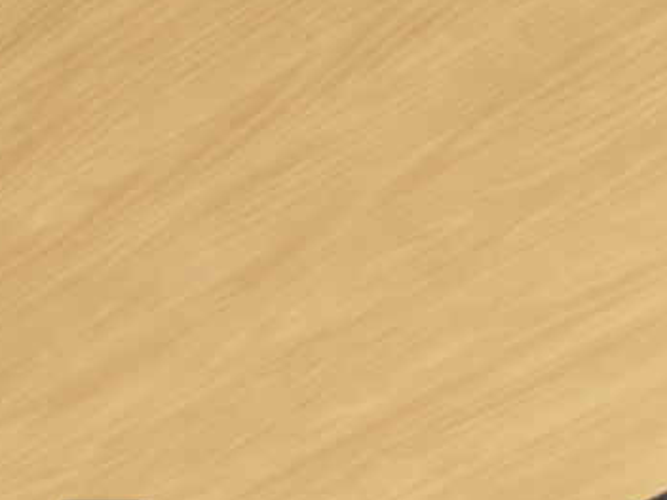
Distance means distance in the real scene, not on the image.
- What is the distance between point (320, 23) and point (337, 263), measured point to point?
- It's about 96 mm.
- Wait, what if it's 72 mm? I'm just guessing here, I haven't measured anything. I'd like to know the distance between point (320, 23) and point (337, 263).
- Approximately 96 mm.
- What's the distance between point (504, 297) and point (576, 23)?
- Around 113 mm.
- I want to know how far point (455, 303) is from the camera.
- Maybe 520 mm.
